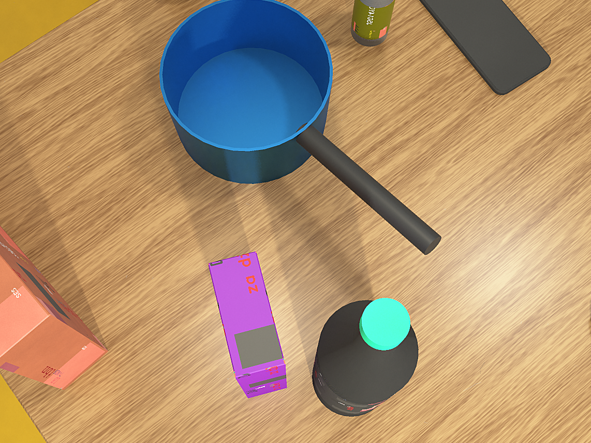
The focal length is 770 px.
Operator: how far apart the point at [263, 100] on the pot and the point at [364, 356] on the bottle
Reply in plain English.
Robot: Around 402 millimetres.
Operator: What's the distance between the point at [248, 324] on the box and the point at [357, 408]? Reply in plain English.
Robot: Roughly 130 millimetres in a straight line.
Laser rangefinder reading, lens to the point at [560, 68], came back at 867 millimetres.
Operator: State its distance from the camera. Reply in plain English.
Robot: According to the information above, 867 millimetres.
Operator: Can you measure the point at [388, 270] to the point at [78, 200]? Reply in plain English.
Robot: 333 millimetres
